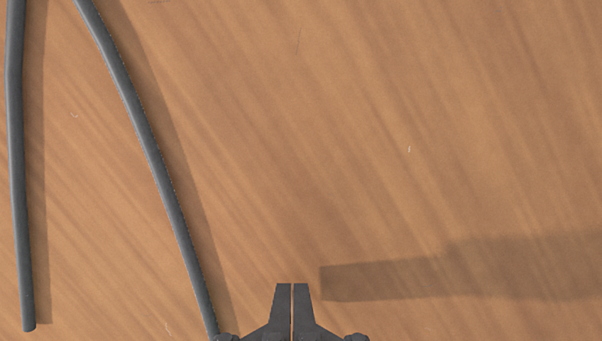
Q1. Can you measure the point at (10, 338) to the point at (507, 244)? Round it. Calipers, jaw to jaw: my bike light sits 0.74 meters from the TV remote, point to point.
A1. about 0.22 meters

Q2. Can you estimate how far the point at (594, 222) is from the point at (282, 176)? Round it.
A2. about 0.11 meters

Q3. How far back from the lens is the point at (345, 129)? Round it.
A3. about 0.15 meters

